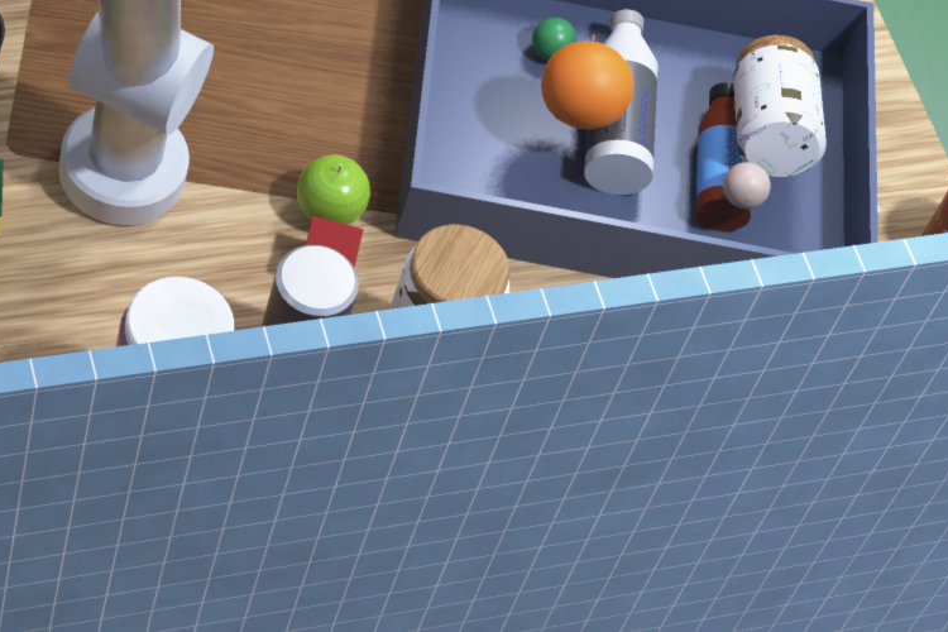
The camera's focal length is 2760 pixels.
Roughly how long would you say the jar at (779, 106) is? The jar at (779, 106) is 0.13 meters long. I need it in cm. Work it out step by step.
Real size = 13.0 cm (given)
No estimate is needed, so the answer is 13.0 cm.
